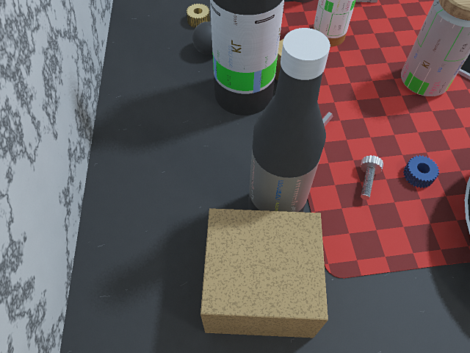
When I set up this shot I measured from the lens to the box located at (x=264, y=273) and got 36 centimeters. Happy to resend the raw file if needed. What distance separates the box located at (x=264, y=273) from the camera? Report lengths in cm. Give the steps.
Distance from the camera ≈ 36.0 cm (given)
Answer: 36.0 cm
